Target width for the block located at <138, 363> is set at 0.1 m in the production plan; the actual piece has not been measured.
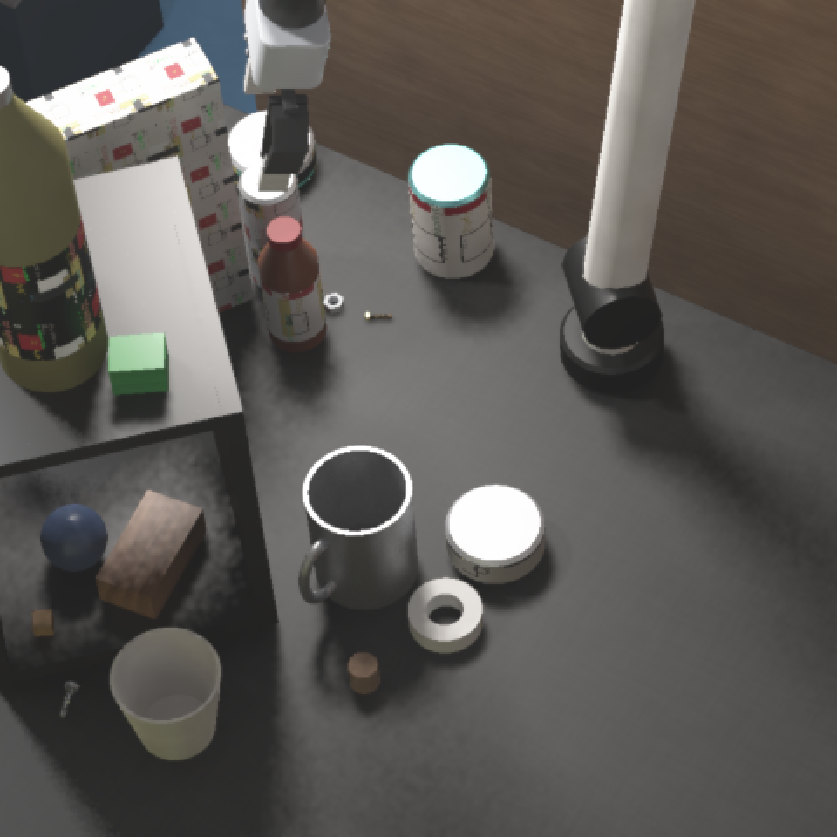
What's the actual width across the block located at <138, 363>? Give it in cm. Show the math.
Distance from the camera ≈ 237.9 cm
Opposite edges: (108, 365), (167, 361)
Apparent size = √((167 − 108)² + (365 − 361)²) = 59 px
Focal length ≈ 3060 px
Physical size = distance from the camera × apparent size / focal length = 237.9 × 59 / 3060 = 4.6 cm
